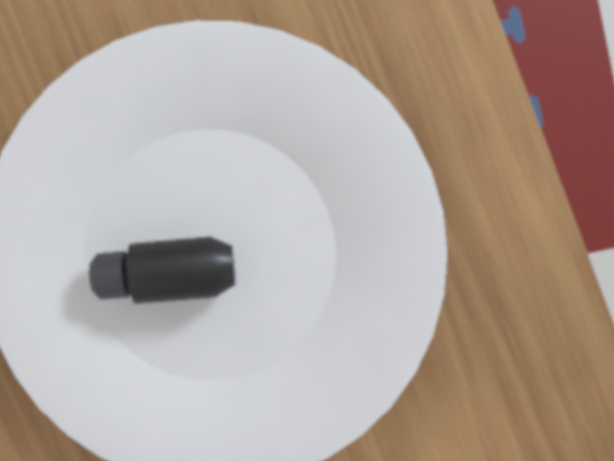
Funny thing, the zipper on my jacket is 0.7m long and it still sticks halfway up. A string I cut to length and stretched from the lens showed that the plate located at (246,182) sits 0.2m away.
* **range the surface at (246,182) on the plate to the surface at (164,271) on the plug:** 0.03m.
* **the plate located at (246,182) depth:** 0.2m.
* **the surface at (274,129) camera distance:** 0.2m.
